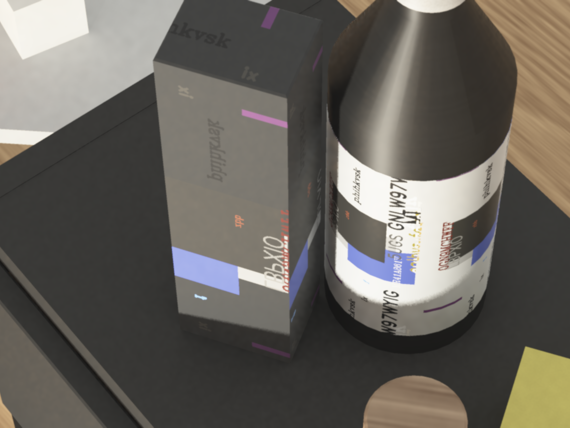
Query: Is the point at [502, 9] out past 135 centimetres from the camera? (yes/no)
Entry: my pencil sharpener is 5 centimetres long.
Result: Yes
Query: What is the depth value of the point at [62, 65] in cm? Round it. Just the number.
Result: 126
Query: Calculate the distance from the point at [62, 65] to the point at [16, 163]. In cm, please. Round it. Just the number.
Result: 41
